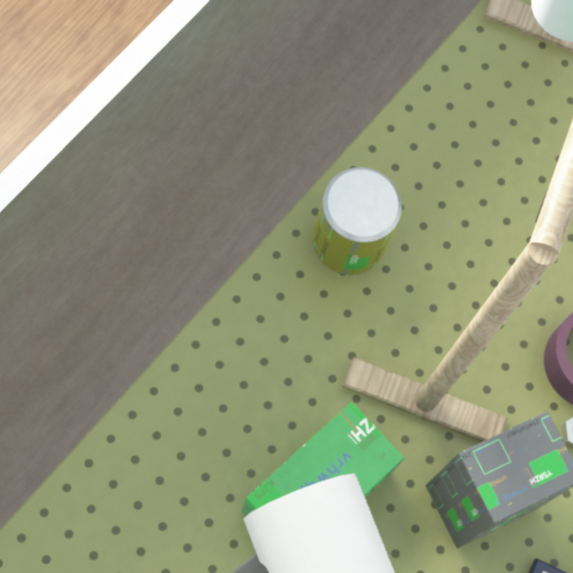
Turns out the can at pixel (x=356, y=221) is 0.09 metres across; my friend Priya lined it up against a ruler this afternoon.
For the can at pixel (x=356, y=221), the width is 0.09 metres.
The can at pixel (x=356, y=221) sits 1.76 metres from the camera.
